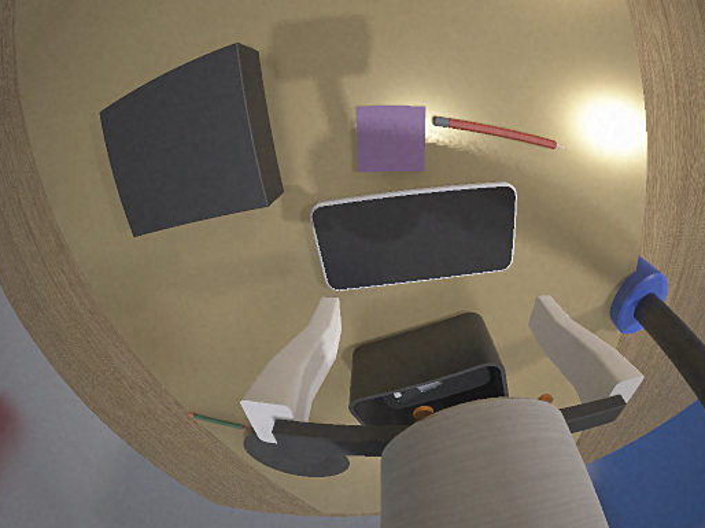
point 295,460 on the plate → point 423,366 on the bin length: 14 inches.
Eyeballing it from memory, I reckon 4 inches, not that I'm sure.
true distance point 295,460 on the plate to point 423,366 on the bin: 14 inches.
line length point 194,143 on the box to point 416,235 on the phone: 7 inches.
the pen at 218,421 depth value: 16 inches.
